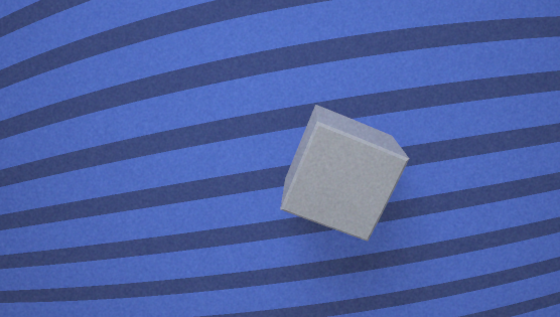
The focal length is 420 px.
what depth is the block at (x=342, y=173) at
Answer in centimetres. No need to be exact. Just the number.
15

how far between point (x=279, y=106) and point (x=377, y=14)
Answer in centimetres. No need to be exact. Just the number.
6

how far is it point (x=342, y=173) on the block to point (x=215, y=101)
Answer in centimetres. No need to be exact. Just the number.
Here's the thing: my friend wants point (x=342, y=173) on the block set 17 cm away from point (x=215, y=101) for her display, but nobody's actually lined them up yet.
7

